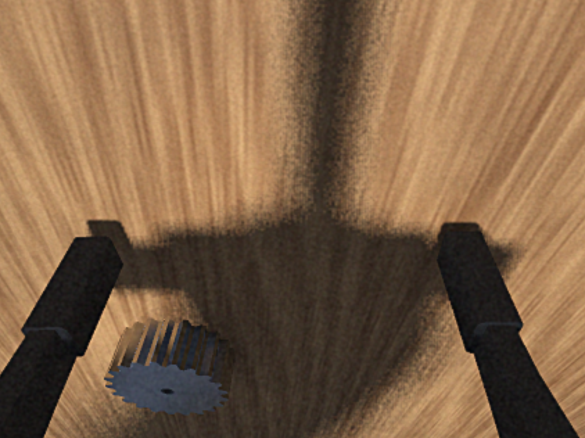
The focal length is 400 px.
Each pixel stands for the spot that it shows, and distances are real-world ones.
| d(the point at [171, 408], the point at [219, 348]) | 3.9 cm |
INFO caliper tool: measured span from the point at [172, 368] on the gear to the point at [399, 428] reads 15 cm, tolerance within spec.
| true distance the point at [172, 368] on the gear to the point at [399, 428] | 15 cm |
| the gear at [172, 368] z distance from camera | 15.1 cm |
